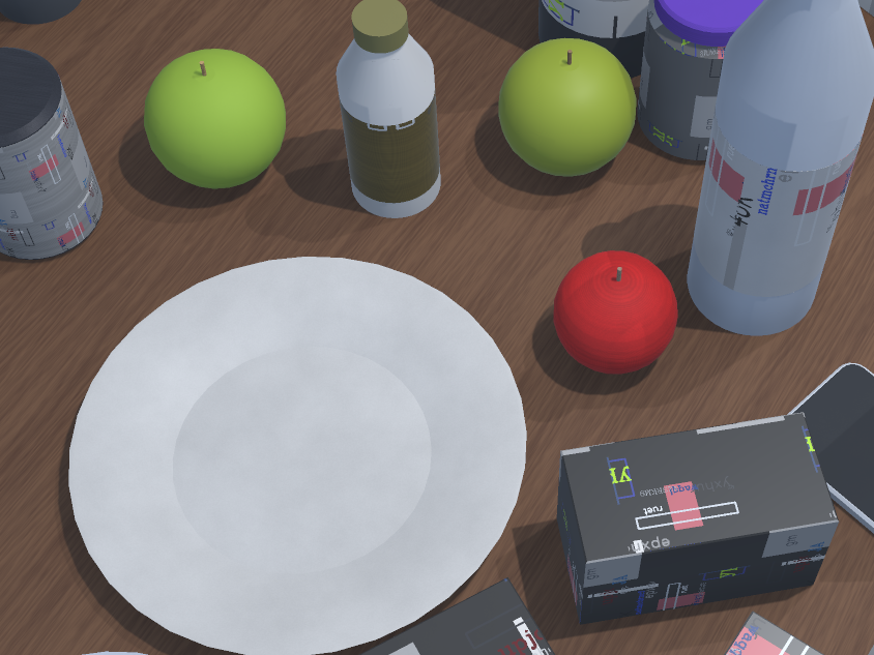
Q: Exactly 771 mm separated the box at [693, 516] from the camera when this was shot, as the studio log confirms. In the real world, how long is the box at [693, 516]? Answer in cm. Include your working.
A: Distance from the camera = 77.1 cm (from the question)
Endpoints: (561, 539), (829, 493)
Apparent span = √((829 - 561)² + (539 - 493)²) = 272 px
Focal length ≈ 1540 px
Physical span = distance from the camera · apparent span / focal length = 77.1 · 272 / 1540 = 13.6 cm
